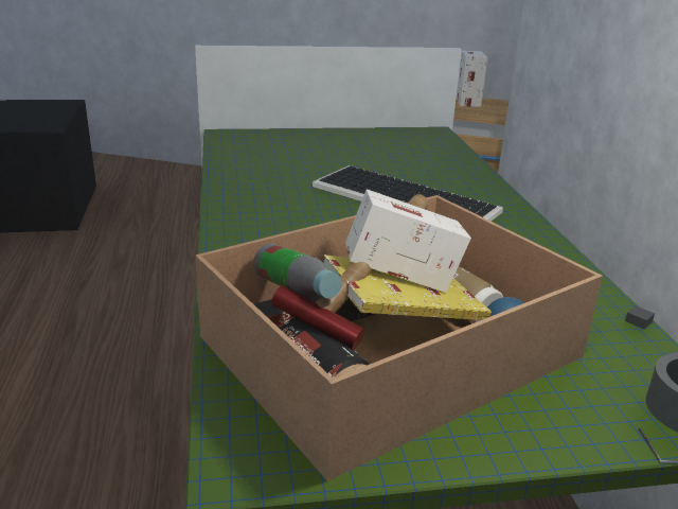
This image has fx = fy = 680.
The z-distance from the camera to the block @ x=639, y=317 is 94.3 centimeters.
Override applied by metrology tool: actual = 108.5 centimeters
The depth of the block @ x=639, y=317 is 108.5 centimeters.
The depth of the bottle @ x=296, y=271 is 89.1 centimeters.
